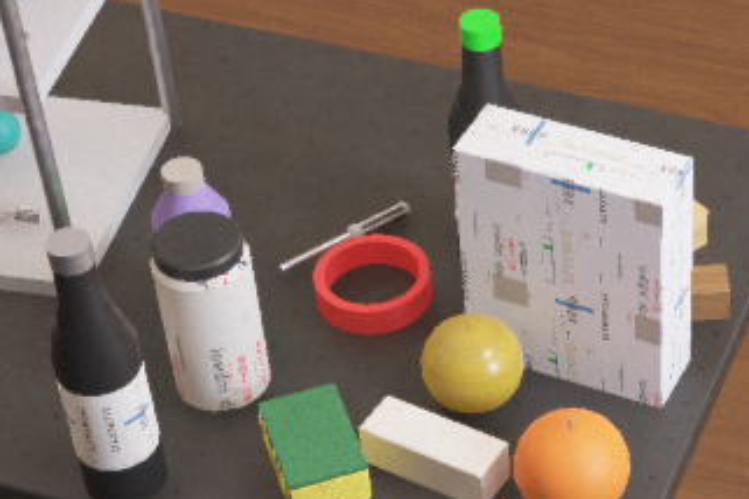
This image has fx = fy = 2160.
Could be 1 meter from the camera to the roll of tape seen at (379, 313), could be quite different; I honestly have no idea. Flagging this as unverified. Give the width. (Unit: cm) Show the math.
Distance ≈ 172.1 cm
Edge pixels: (316, 284), (430, 284)
Apparent size = 430 - 316 = 114 px
Real size = distance * apparent size / focal length = 172.1 * 114 / 2160 = 9.1 cm
